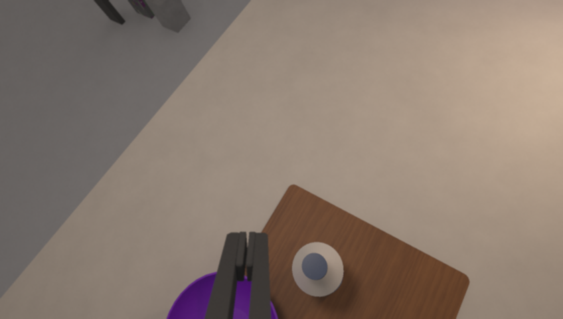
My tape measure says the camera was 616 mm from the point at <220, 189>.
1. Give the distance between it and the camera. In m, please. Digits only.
0.616
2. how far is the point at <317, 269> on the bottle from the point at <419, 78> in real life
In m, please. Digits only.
0.479
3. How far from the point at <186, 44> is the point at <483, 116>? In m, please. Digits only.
1.899
